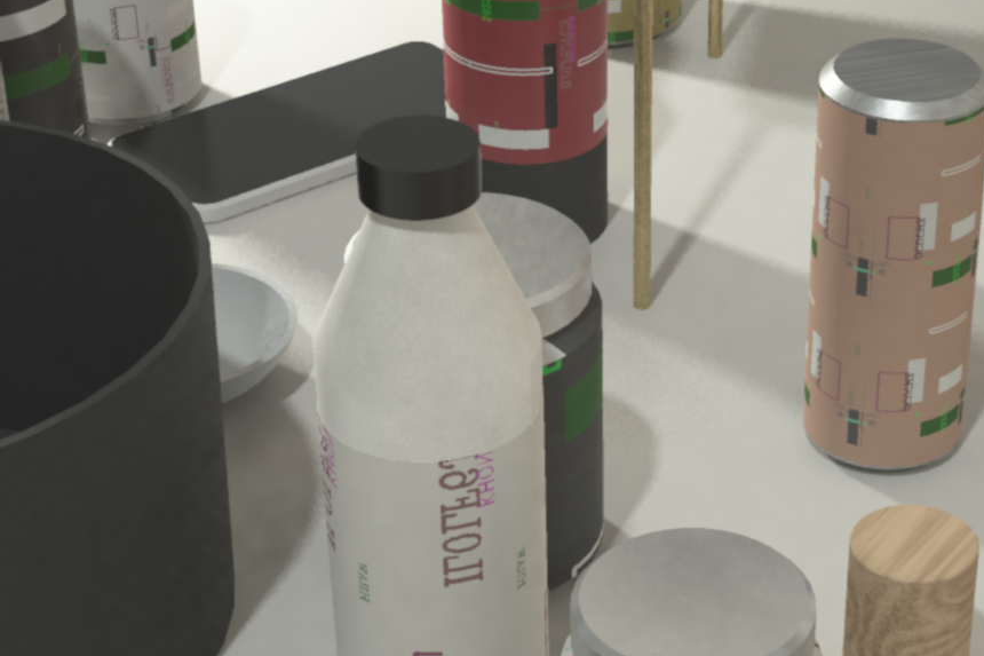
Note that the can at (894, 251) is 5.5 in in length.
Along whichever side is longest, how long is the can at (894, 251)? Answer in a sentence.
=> I'll go with the given 5.5 in.
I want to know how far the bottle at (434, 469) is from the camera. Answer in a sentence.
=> The depth is 23.1 in.
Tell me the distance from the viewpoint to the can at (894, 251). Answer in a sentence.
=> That's 28.6 in.
